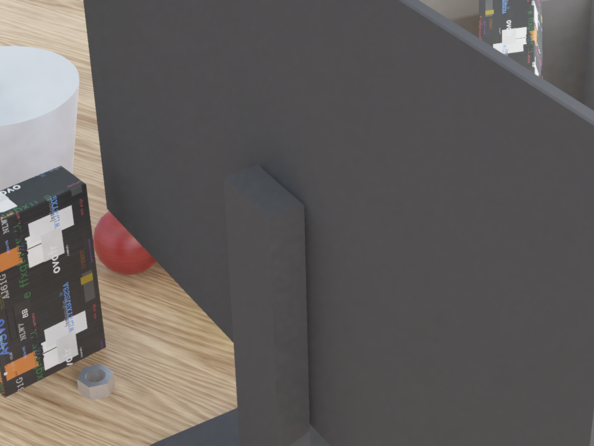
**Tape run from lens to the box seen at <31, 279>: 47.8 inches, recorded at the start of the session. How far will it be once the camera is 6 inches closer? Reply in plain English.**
That comes to 41.8 inches.

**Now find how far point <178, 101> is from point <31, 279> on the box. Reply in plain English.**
It comes to 8.9 inches.

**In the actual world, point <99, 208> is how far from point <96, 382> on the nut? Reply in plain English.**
I get 11 inches.

